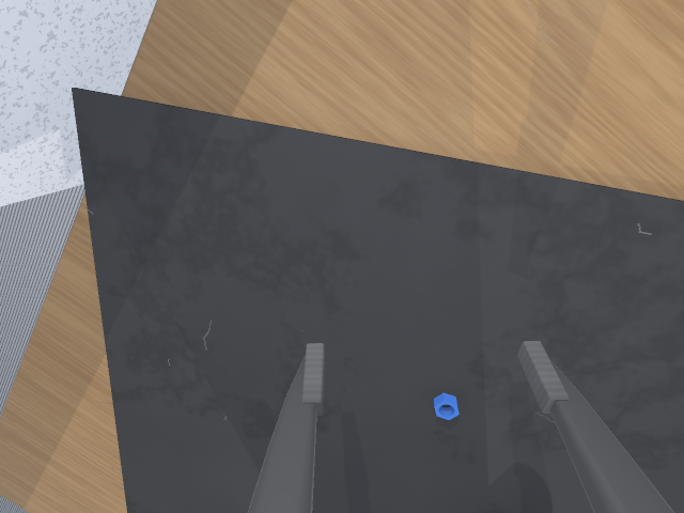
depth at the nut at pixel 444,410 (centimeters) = 17
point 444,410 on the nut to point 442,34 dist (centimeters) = 15
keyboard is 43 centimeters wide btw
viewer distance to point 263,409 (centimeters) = 19
